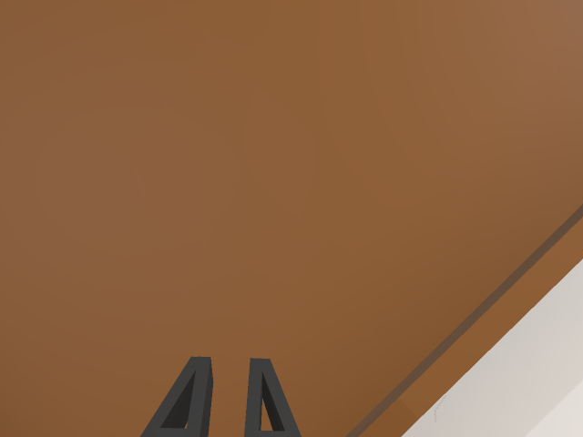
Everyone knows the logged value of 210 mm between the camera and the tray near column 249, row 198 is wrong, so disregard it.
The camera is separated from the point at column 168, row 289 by 219 mm.
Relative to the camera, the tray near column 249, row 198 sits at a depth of 220 mm.
